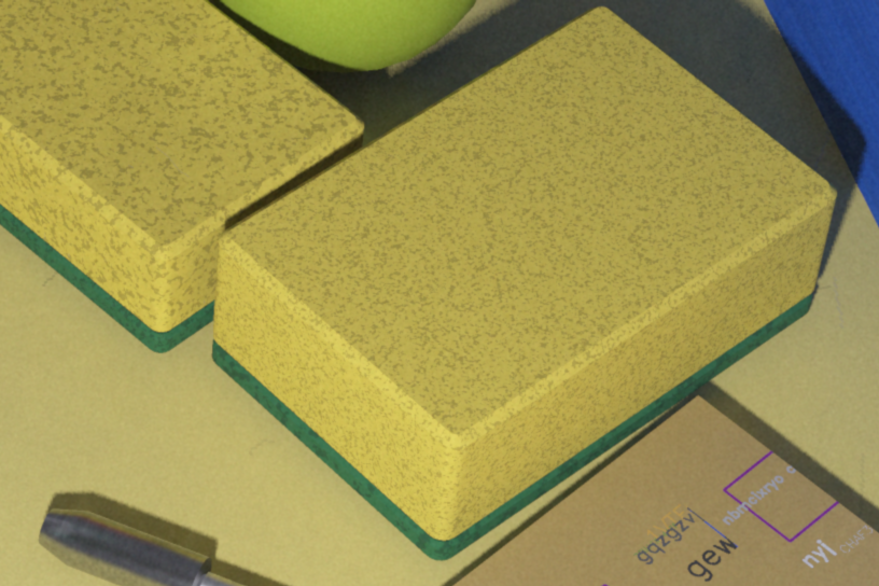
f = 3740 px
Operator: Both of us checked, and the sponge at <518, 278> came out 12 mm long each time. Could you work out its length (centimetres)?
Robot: That 12 mm doesn't fit this picture. I'd estimate 12 centimeters.
